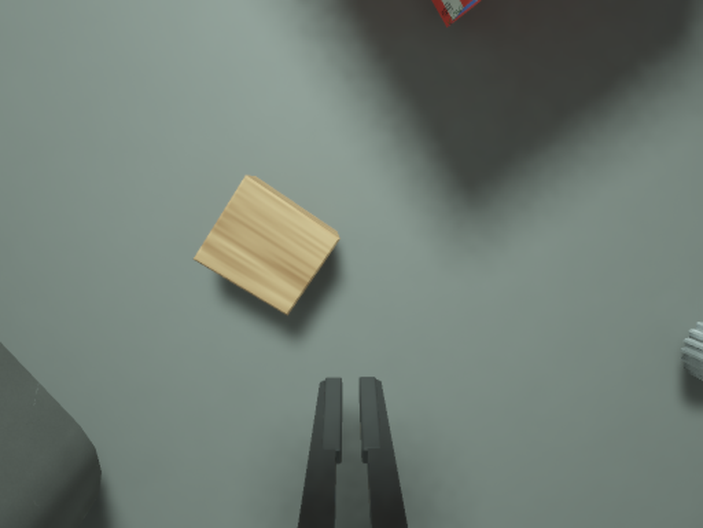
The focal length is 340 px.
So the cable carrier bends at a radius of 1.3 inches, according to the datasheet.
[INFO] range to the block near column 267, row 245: 5 inches
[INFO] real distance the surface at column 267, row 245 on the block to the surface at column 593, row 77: 6.1 inches
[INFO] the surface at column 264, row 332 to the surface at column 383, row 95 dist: 4.5 inches
